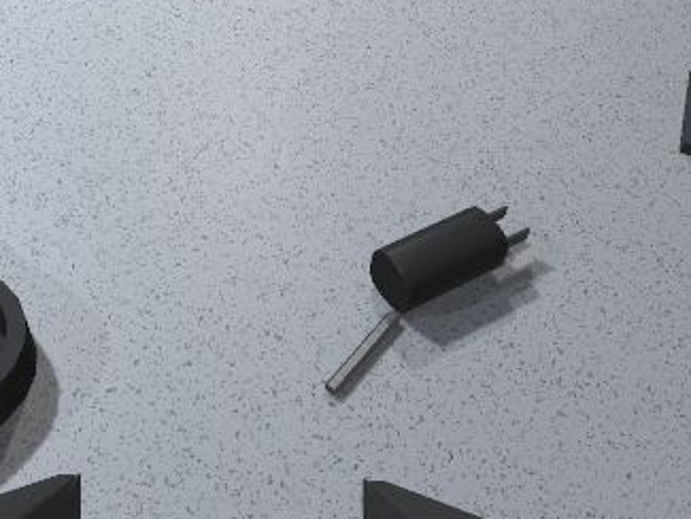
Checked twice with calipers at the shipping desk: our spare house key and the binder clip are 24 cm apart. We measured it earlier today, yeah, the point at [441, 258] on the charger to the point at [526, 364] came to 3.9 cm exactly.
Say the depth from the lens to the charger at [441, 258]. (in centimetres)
23.7 cm
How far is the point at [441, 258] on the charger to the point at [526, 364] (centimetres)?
3.9 cm
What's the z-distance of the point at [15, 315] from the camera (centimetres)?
20.8 cm
